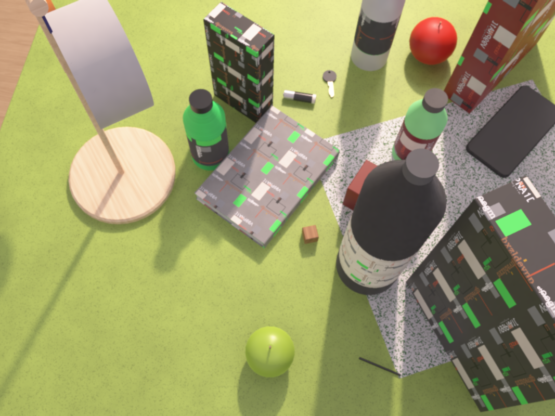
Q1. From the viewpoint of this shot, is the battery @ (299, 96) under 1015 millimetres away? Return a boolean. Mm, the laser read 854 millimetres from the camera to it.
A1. True

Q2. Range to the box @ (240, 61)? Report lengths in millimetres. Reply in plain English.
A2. It's 736 millimetres away.

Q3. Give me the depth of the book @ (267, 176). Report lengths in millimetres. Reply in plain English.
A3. It's 795 millimetres away.

